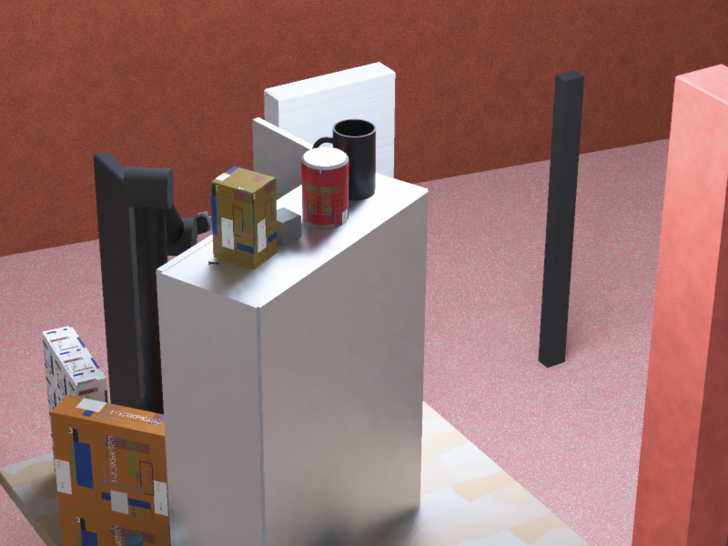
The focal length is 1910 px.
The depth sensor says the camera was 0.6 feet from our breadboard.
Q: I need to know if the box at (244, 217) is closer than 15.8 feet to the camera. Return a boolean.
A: True
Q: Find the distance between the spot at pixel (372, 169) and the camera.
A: Estimated at 10.1 feet.
